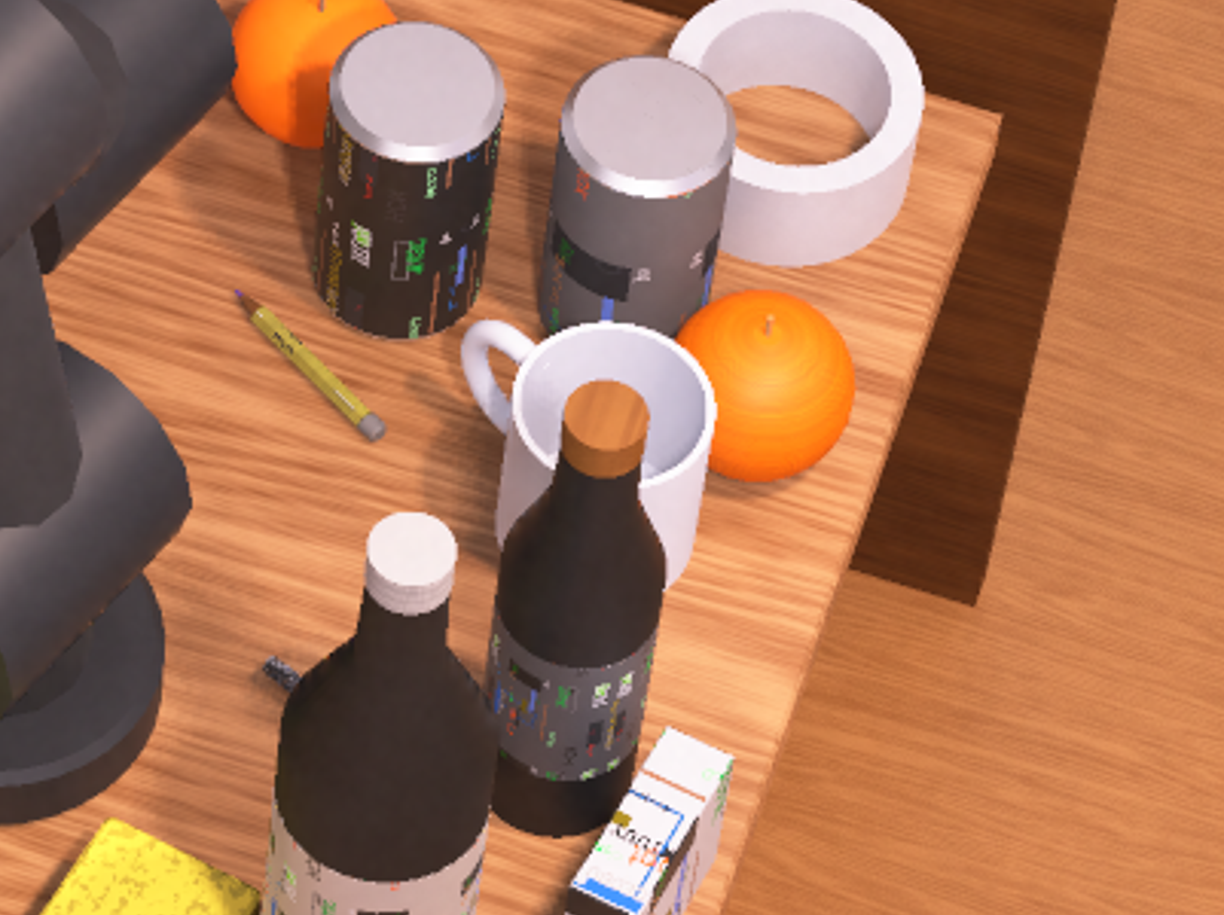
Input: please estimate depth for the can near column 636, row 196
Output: ~3.01 m.
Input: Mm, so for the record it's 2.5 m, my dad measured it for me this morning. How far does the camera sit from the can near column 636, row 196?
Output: 2.5 m.
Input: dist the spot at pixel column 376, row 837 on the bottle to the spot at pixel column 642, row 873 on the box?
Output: ~0.13 m.
